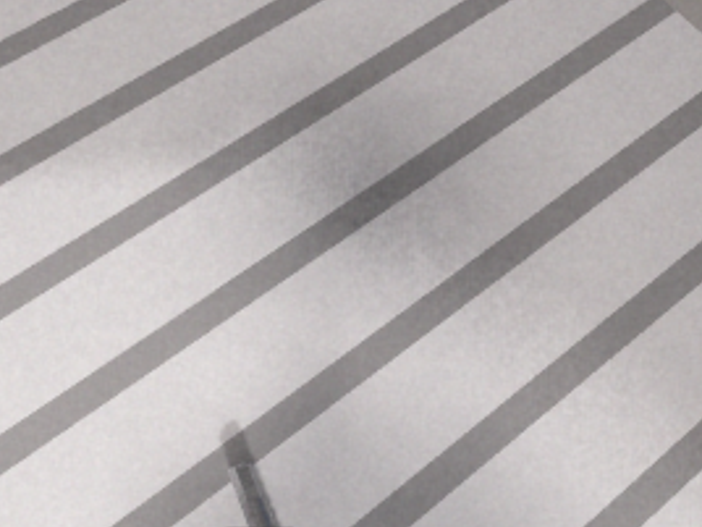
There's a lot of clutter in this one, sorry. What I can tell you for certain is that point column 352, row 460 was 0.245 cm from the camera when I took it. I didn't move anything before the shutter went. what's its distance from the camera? It looks closer to 0.245 meters, so I'd double-check that 0.245 cm.
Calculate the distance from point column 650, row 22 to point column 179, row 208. 0.194 meters
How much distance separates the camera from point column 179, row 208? 0.262 meters
